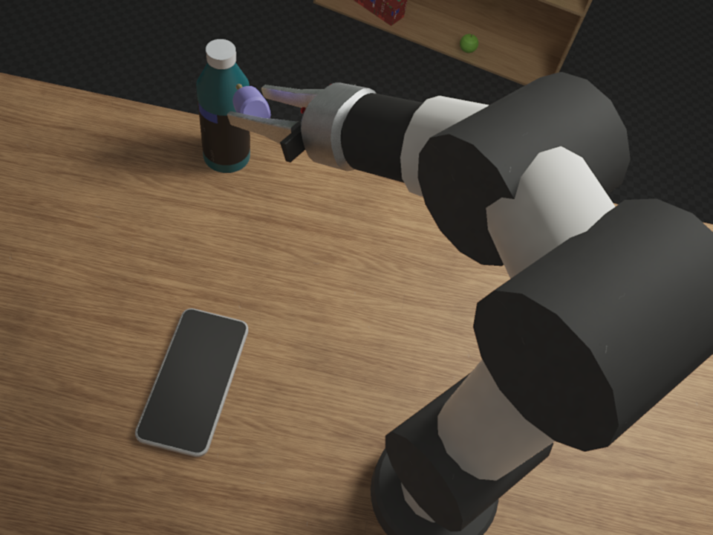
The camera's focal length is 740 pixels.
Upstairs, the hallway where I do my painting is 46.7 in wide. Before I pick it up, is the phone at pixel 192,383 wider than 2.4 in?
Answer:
Yep.
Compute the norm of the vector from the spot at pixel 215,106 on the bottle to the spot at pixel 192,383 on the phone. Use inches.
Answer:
Roughly 11.6 in.
